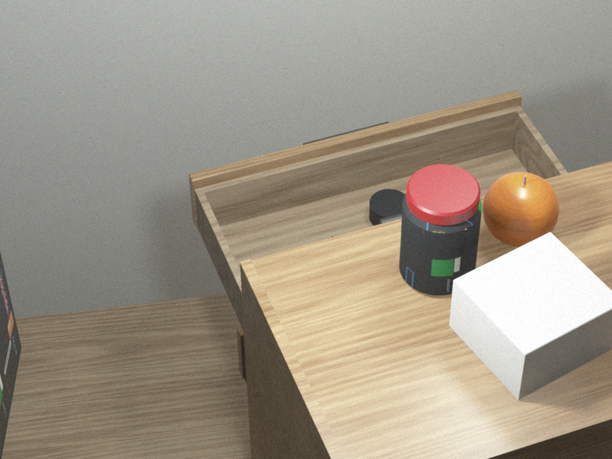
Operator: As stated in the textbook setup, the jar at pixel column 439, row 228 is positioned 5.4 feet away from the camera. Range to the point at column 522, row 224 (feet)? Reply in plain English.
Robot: It's 5.7 feet away.
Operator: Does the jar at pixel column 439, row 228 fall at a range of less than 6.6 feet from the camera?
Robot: Yes.
